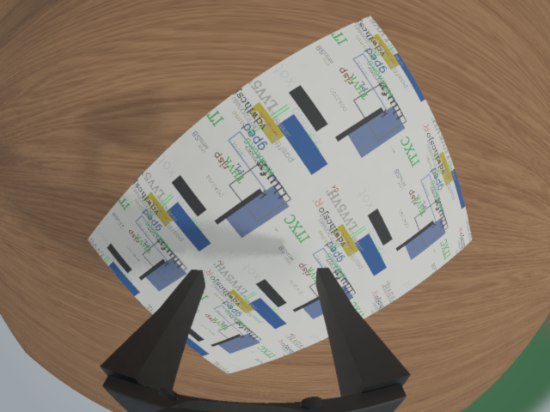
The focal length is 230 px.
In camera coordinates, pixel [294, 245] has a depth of 15.7 centimeters.
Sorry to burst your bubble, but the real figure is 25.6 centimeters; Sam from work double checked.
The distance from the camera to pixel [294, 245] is 25.6 centimeters.
